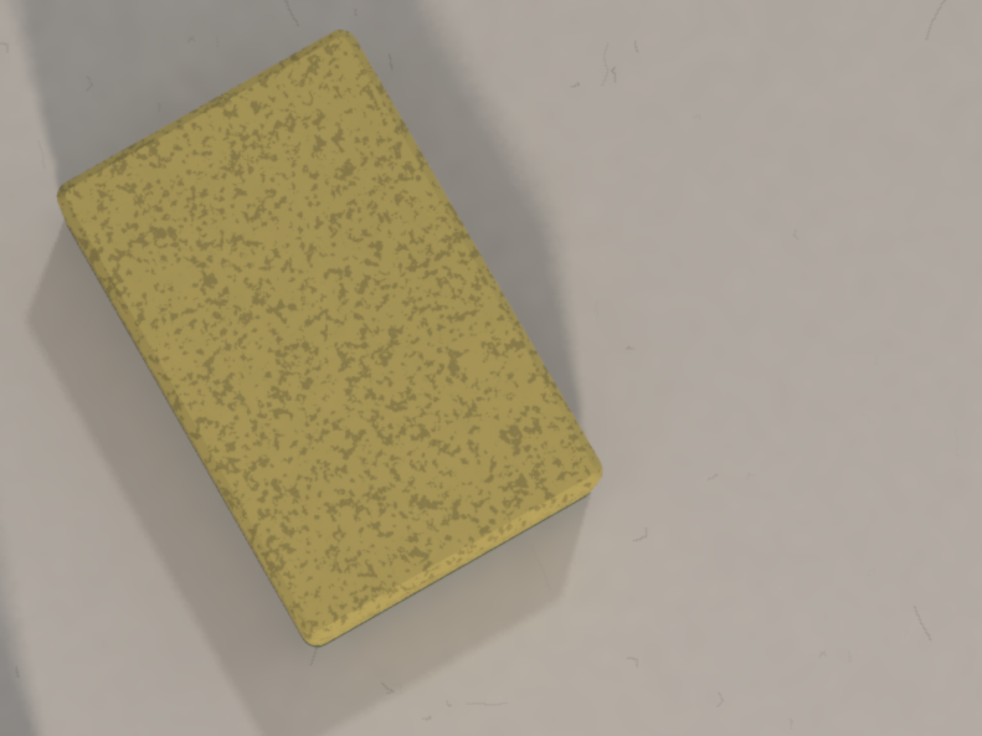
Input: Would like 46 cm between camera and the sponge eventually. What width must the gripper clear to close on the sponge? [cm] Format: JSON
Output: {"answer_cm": 7}
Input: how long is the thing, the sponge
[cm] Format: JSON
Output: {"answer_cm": 11}
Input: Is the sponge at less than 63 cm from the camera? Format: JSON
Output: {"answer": false}
